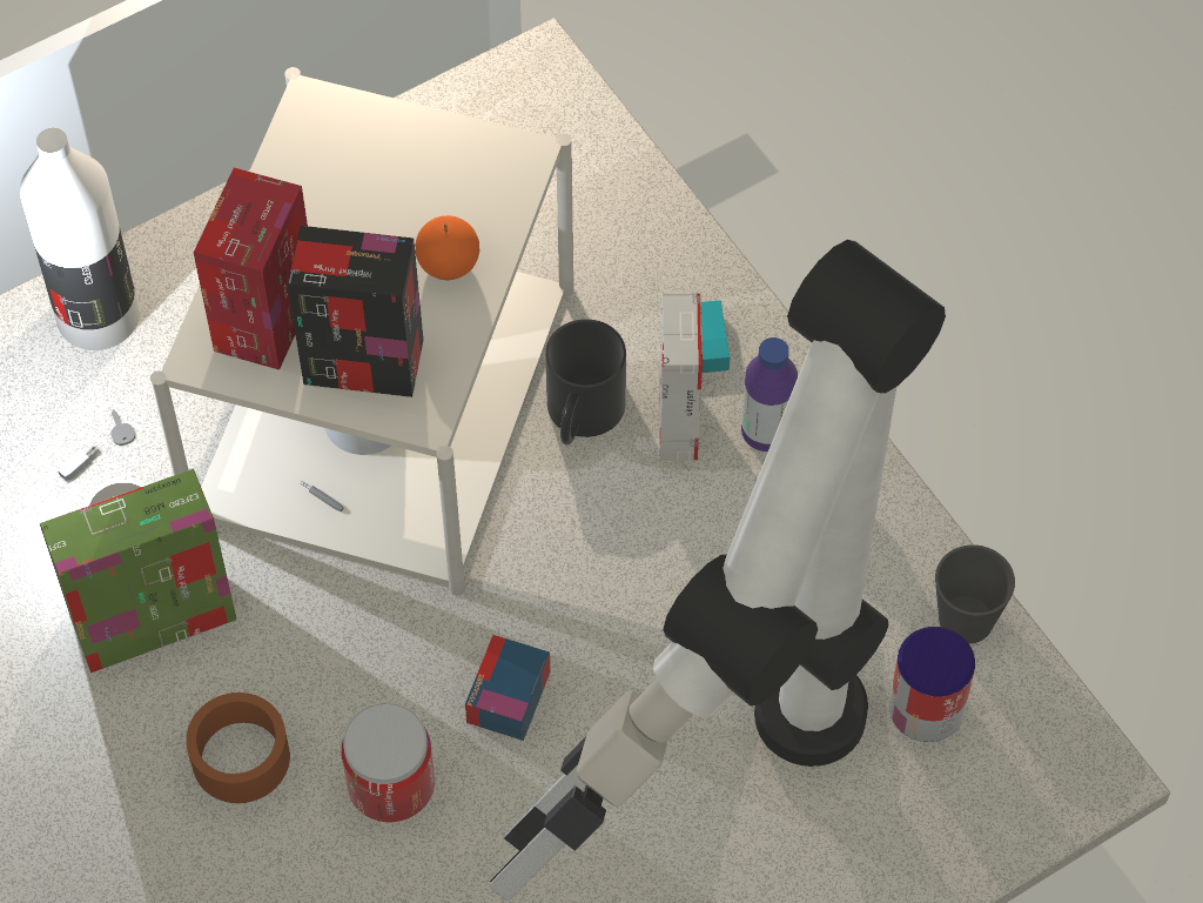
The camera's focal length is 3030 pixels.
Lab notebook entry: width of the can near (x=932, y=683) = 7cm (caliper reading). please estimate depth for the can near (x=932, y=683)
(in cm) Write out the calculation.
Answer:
Real size = 7.0 cm (given)
Endpoints: (894, 676), (968, 691)
Apparent size = √((968 - 894)² + (691 - 676)²) = 76 px
Depth = focal length × real size / apparent size = 3030 × 7.0 / 76 = 279.1 cm
